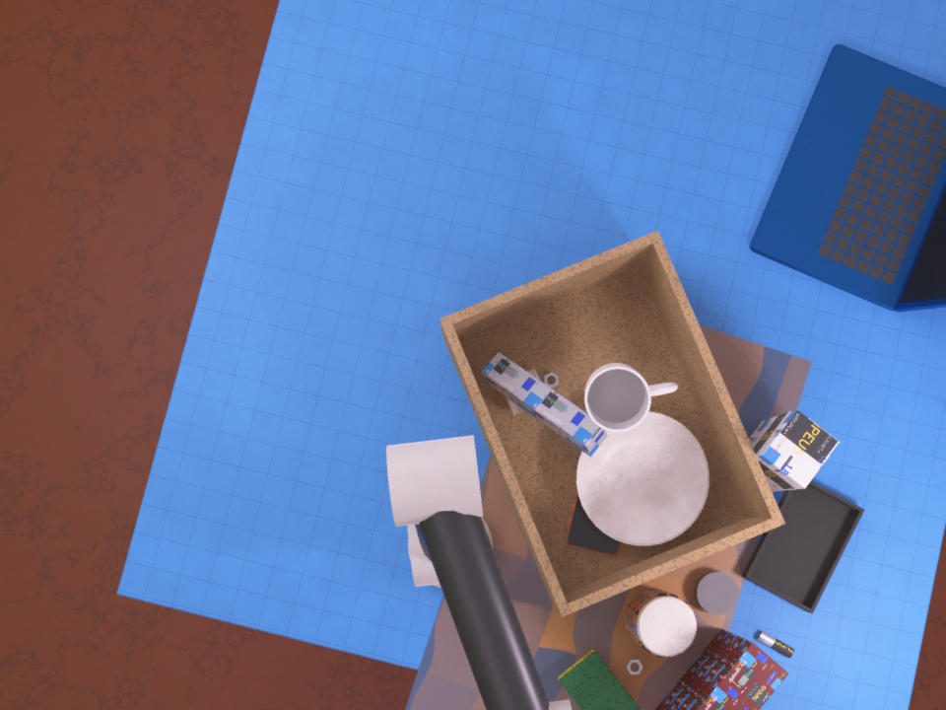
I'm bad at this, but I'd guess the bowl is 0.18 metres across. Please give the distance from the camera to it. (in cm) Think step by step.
Actual size ~ 17.7 cm
Edge pixels: (584, 508), (704, 455)
Size in the image = sqrt((704 - 584)**2 + (508 - 455)**2) = 131 px
Focal length ~ 1330 px
Distance = focal length * actual size / size in the image = 1330 * 17.7 / 131 = 179.7 cm
